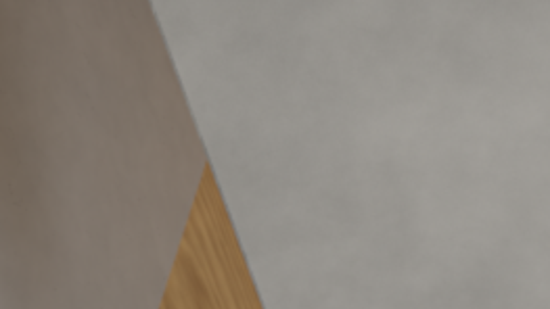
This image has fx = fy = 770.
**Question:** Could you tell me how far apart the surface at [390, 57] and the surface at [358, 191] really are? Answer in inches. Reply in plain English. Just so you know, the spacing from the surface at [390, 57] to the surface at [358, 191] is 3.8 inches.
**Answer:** It comes to 3.8 inches.

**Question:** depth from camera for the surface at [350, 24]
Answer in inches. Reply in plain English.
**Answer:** That's 18.8 inches.

